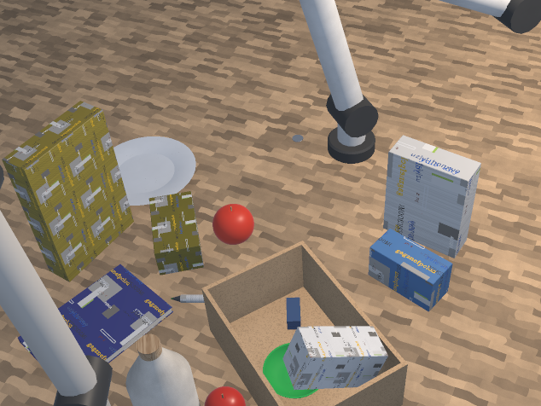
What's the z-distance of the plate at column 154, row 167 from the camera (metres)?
1.61 meters

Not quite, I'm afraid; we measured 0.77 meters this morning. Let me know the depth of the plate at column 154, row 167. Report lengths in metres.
0.77 meters

